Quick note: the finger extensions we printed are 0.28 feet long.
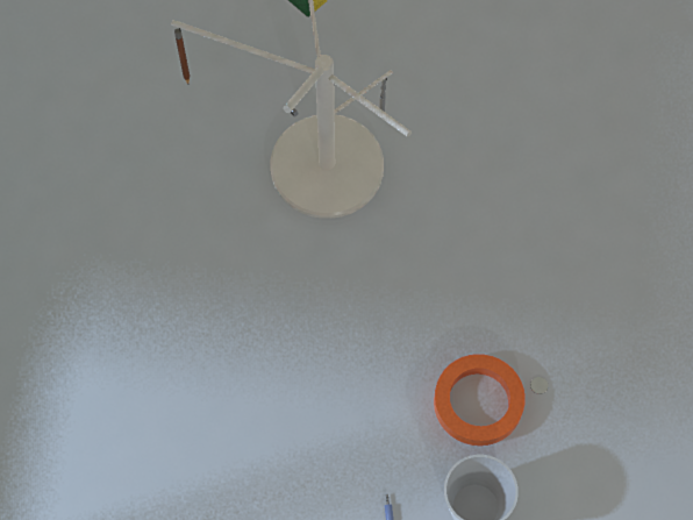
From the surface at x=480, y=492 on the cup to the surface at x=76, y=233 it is 2.1 feet.
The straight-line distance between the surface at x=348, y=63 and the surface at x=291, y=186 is 0.7 feet.
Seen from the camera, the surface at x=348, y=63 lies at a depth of 6.8 feet.
